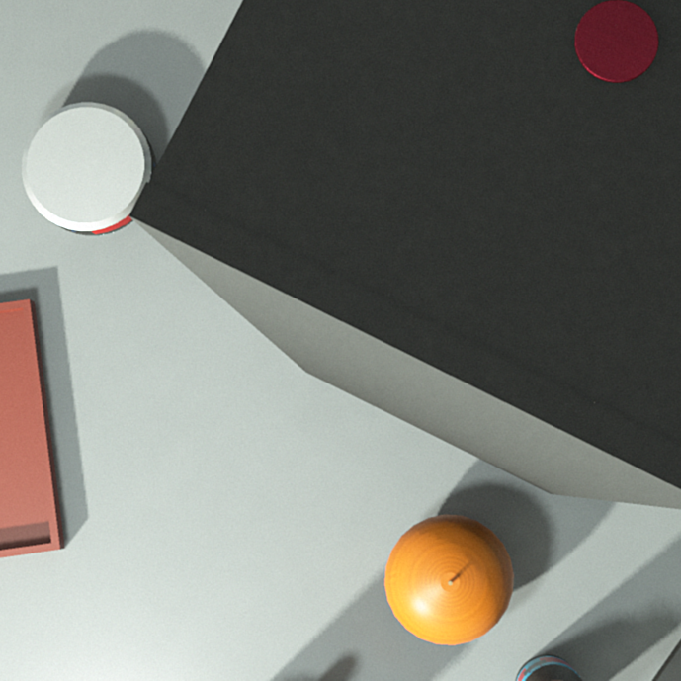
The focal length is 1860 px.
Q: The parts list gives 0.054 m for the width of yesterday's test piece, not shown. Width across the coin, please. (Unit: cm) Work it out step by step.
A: Depth: about 50.5 cm
Endpoints: (574, 41), (657, 41)
Size in pixels = 657 - 574 = 83 px
Actual size = depth * size in pixels / focal length = 50.5 * 83 / 1860 = 2.3 cm
